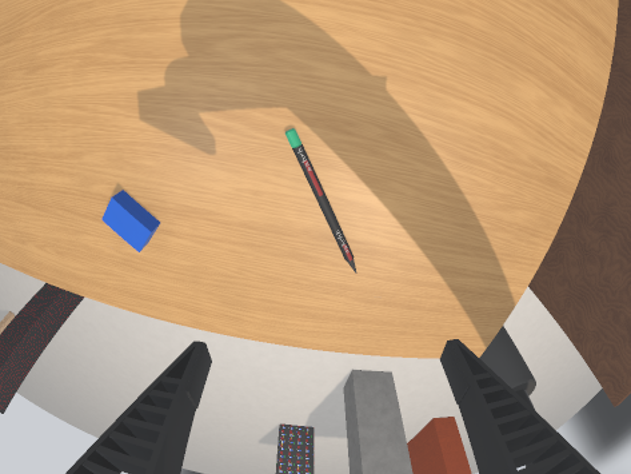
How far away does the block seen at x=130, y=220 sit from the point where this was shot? The block seen at x=130, y=220 sits 20.7 centimeters from the camera.
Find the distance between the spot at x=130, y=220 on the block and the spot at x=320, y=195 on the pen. The segment joining the spot at x=130, y=220 on the block and the spot at x=320, y=195 on the pen has a length of 15.5 centimeters.
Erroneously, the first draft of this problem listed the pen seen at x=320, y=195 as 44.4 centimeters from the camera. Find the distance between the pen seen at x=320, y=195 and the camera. The distance between the lens and the pen seen at x=320, y=195 is 20.9 centimeters.
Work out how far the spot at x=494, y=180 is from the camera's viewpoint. The distance from the camera to the spot at x=494, y=180 is 20.7 centimeters.
